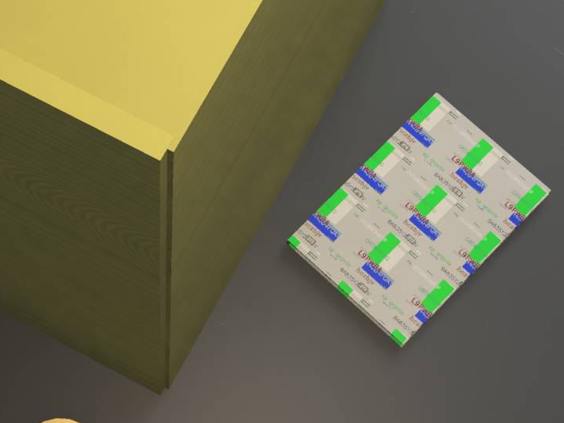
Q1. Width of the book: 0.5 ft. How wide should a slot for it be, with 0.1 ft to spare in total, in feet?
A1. That would be 0.6 ft.

